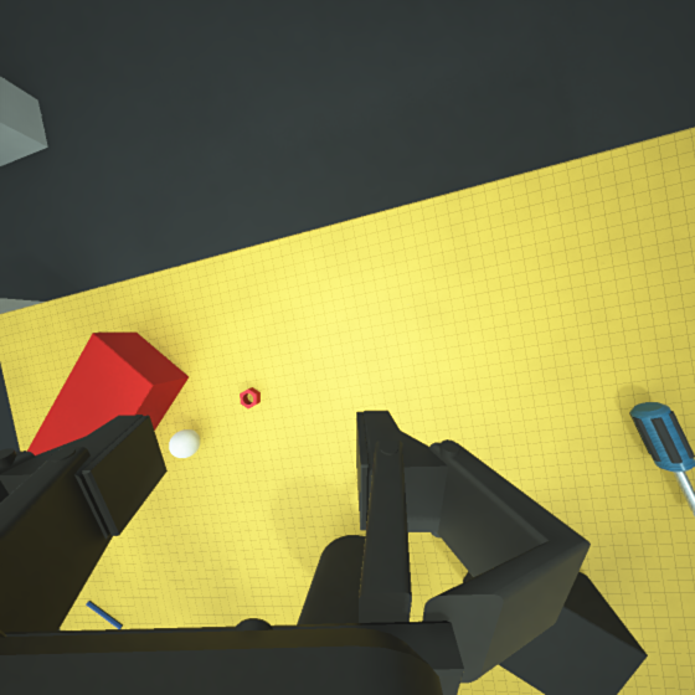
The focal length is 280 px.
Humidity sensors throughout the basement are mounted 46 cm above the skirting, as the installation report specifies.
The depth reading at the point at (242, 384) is 31 cm.
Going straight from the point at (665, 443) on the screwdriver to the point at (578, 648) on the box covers 17 cm.
